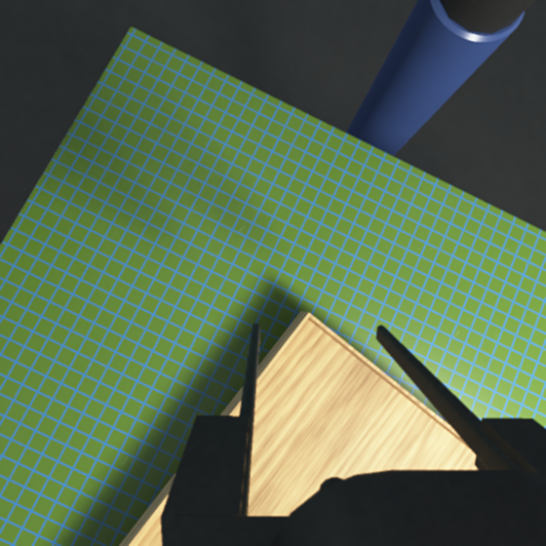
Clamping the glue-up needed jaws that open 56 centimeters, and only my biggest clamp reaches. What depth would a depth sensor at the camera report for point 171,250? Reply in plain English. It's 25.8 centimeters away.
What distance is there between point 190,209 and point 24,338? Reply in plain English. Around 16.5 centimeters, point to point.
